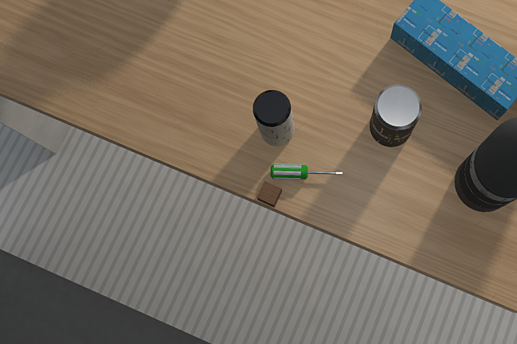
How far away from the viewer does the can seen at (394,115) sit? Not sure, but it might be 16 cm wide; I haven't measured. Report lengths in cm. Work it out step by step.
Physical span: about 6.2 cm
Opposite edges: (374, 105), (415, 125)
Apparent span = sqrt((415 - 374)^2 + (125 - 105)^2) = 46 px
Focal length: about 720 px
Distance from the camera = focal length * physical span / apparent span = 720 * 6.2 / 46 = 97.0 cm
